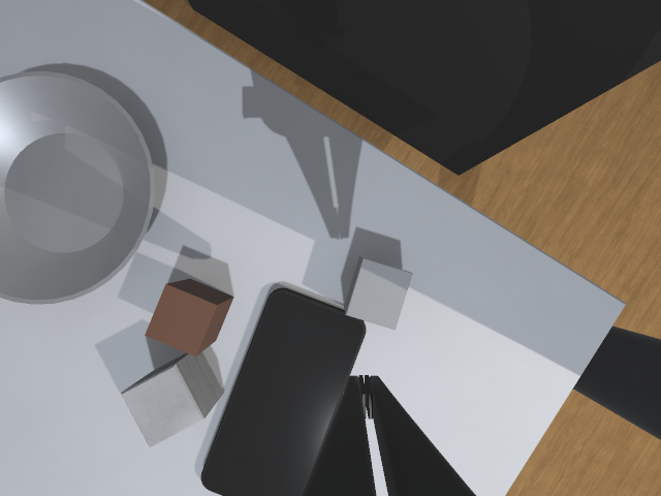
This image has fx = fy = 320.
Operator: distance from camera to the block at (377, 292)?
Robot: Roughly 8 inches
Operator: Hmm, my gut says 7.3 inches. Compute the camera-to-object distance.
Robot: Roughly 8 inches
